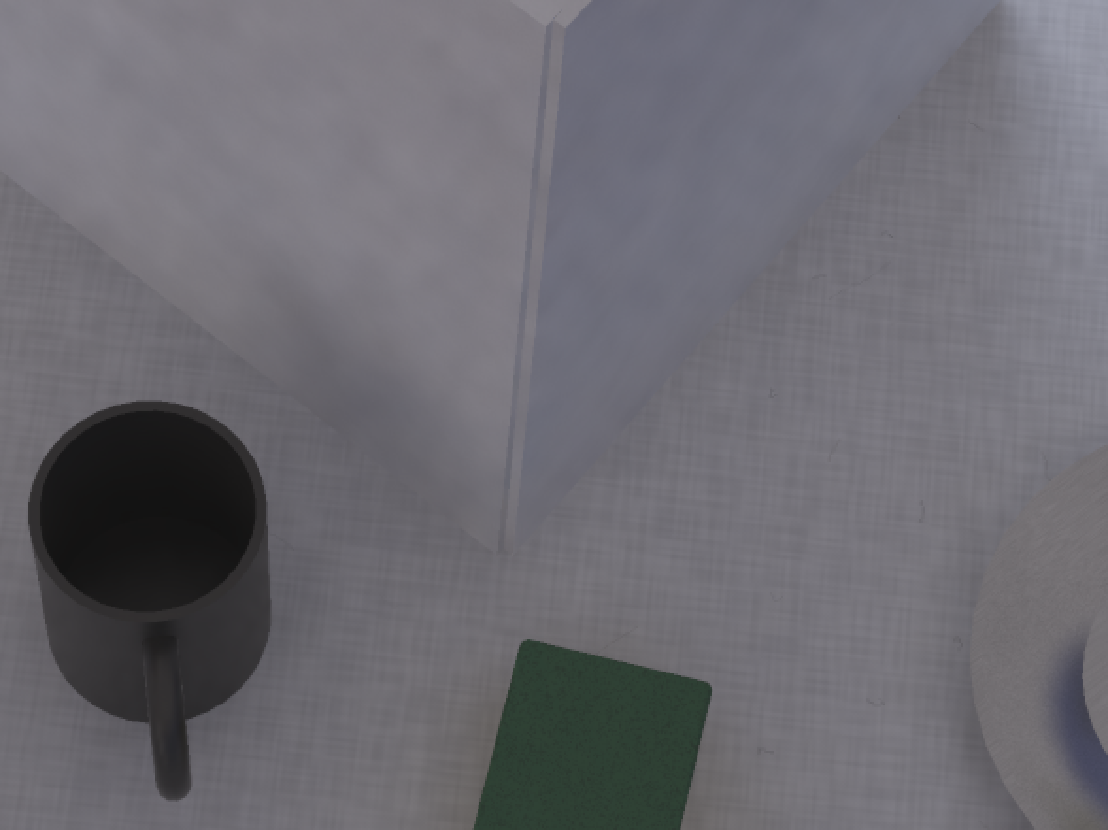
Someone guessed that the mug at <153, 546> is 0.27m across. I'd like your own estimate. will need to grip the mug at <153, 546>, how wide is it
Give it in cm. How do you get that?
Distance from the camera ≈ 120.1 cm
Opposite edges: (44, 611), (268, 591)
Size in pixels = √((268 − 44)² + (611 − 591)²) = 225 px
Focal length ≈ 4370 px
True size = distance from the camera × size in pixels ÷ focal length = 120.1 × 225 ÷ 4370 = 6.2 cm
